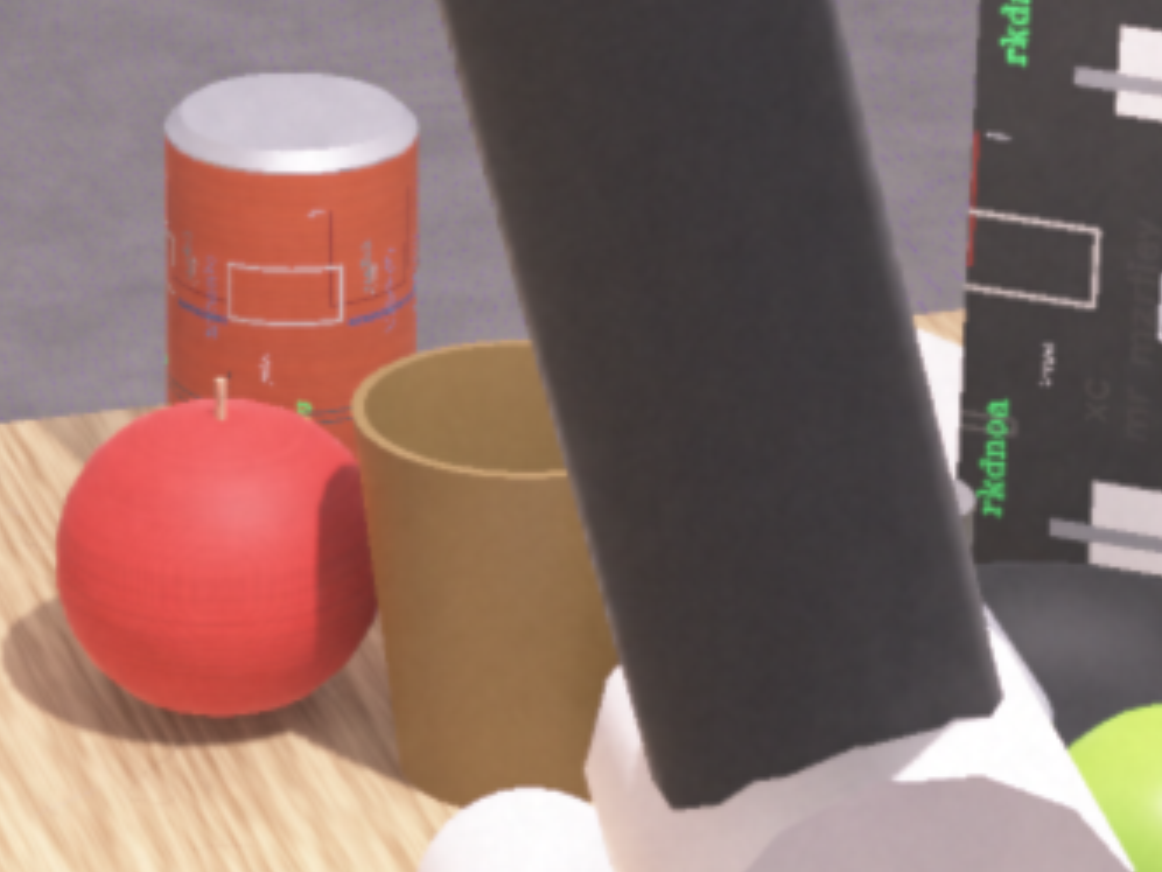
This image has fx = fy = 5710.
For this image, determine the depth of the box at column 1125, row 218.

Approximately 1.46 meters.

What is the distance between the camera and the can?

Depth: 1.47 meters.

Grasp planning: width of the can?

Around 0.06 meters across.

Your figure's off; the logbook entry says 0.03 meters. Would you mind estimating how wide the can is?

0.03 meters

